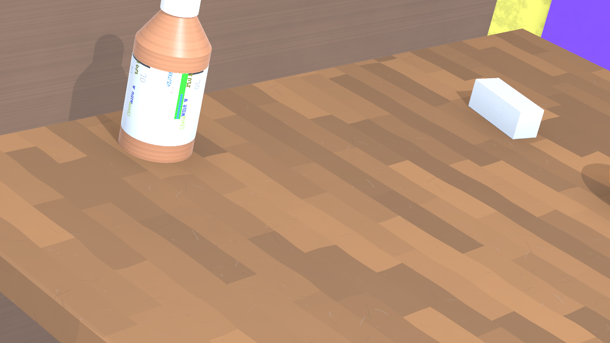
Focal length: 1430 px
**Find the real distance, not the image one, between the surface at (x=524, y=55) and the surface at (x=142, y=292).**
704 mm

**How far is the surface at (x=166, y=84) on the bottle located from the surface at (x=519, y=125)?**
373 mm

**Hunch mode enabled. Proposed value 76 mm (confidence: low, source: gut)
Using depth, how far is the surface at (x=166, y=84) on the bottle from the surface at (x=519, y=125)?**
373 mm

